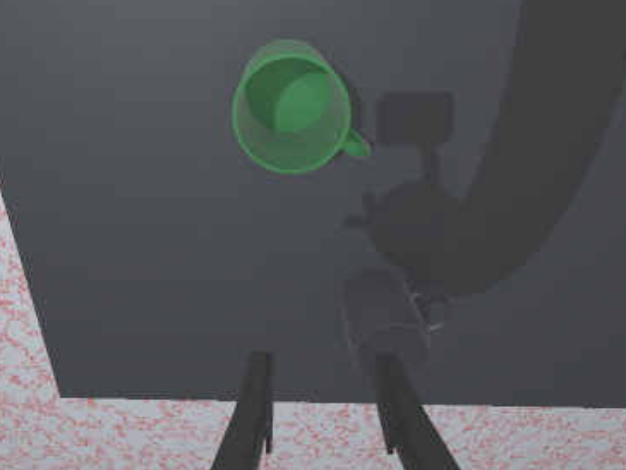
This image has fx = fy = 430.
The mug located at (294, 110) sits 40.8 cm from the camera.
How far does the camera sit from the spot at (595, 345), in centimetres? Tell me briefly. 60 cm from the camera.
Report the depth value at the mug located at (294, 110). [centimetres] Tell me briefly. I'll go with the given 40.8 cm.
